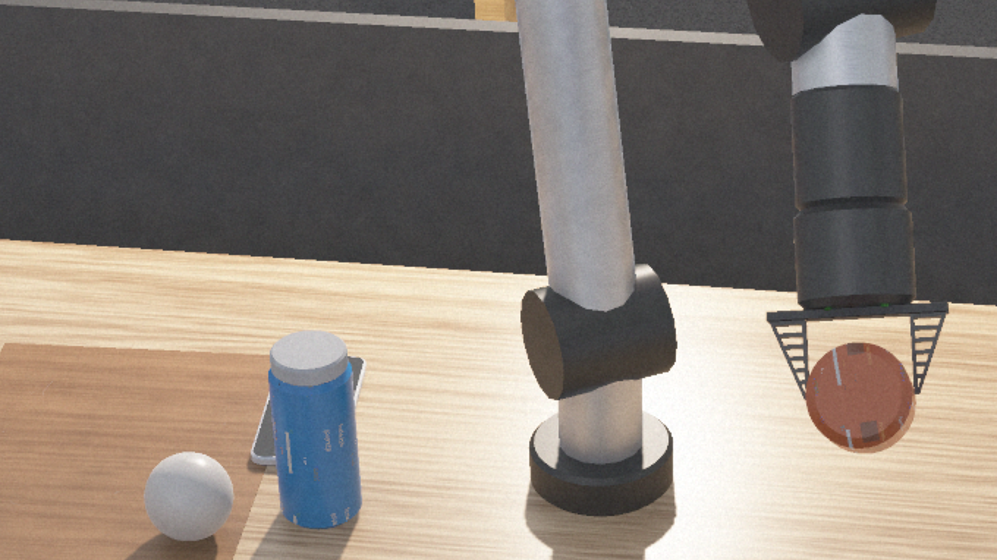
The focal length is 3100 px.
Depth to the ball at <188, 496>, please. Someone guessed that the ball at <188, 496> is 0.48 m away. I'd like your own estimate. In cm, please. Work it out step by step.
True size ~ 6.6 cm
Edge pixels: (157, 528), (220, 464)
Size in pixels = sqrt((220 - 157)**2 + (528 - 464)**2) = 90 px
Distance = focal length * true size / size in pixels = 3100 * 6.6 / 90 = 227.3 cm
